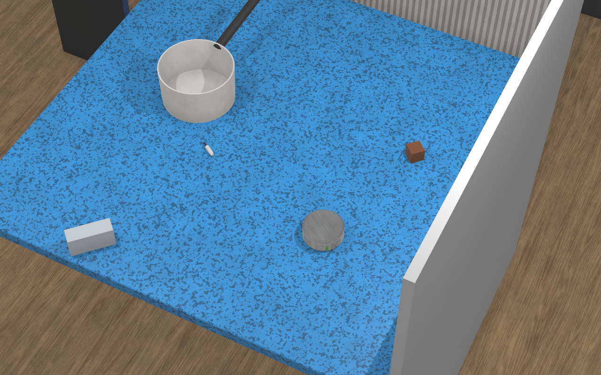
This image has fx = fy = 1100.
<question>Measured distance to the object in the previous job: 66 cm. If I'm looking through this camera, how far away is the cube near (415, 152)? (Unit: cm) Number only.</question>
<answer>234</answer>
